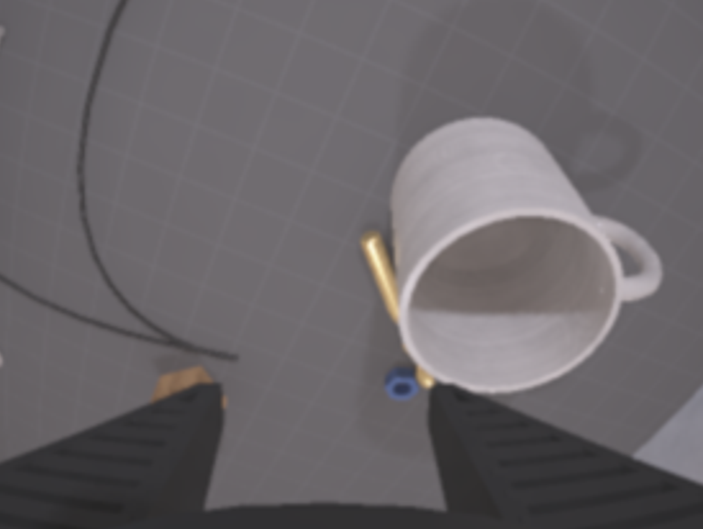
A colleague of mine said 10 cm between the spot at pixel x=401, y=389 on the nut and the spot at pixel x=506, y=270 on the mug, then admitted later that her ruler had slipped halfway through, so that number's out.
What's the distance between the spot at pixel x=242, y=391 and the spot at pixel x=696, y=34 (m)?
It's about 0.35 metres.

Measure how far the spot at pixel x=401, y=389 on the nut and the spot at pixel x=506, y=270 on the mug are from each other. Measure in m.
Looks like 0.111 metres.

